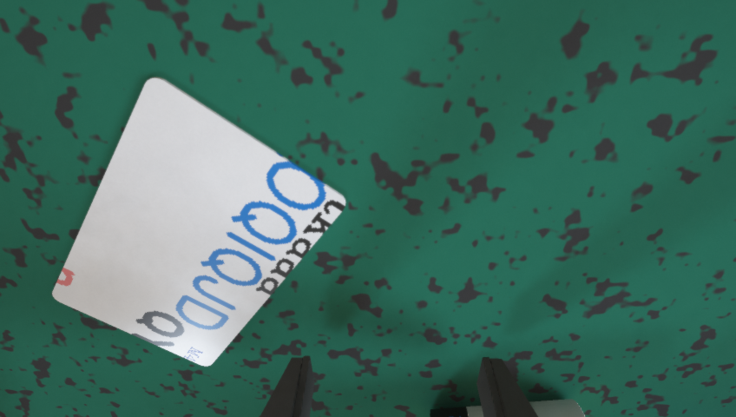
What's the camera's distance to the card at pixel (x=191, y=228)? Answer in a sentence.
Seen from the camera, the card at pixel (x=191, y=228) lies at a depth of 4.4 inches.

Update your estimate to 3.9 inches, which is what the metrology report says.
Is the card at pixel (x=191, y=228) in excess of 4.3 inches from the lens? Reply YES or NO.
NO.

